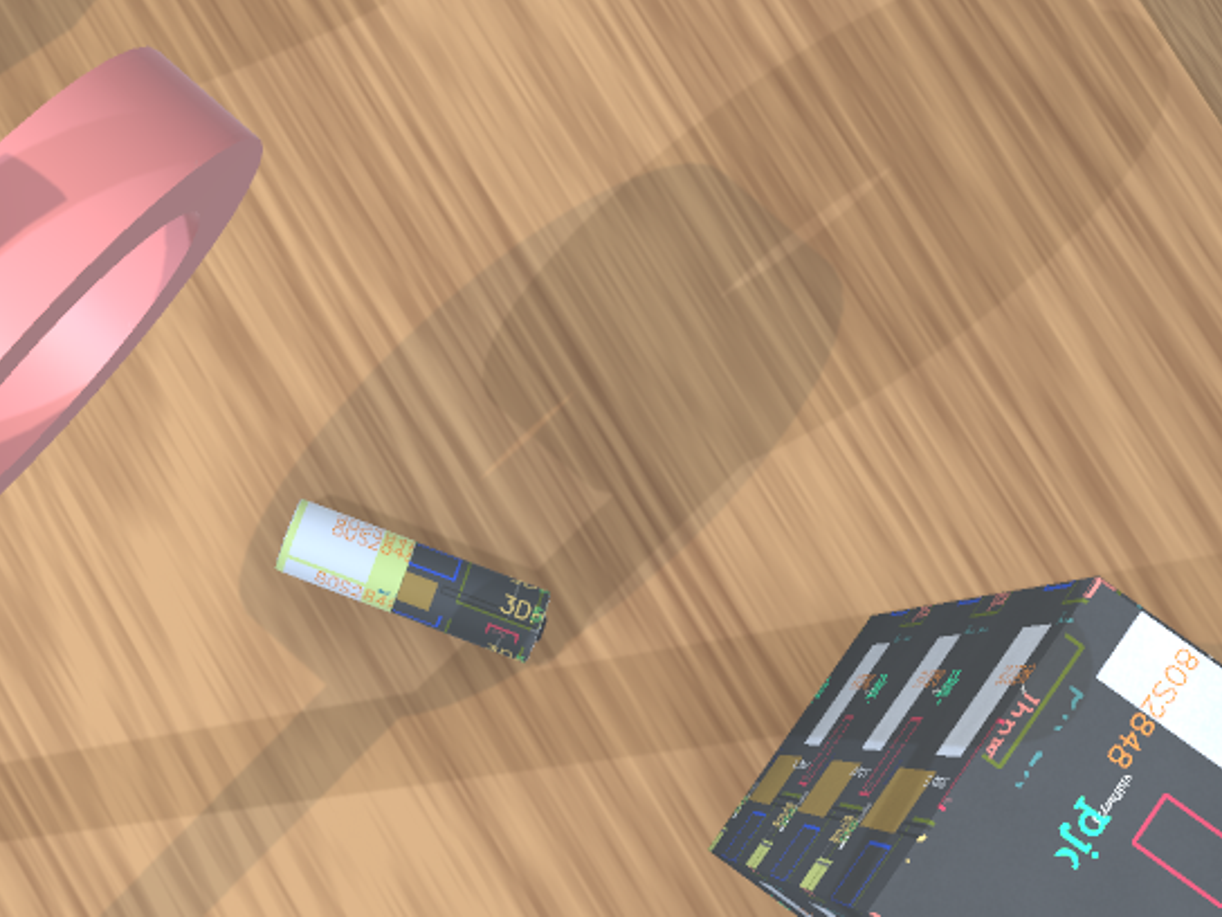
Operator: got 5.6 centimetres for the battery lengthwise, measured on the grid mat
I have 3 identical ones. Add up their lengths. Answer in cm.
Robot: That would be 16.8 centimetres.
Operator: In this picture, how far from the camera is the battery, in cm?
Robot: 59.9 centimetres.
